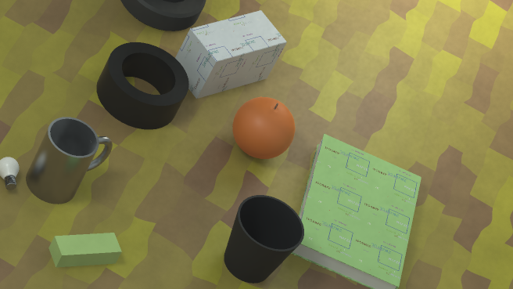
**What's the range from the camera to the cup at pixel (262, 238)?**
About 2.73 m

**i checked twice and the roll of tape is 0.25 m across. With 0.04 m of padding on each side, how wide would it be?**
0.33 m

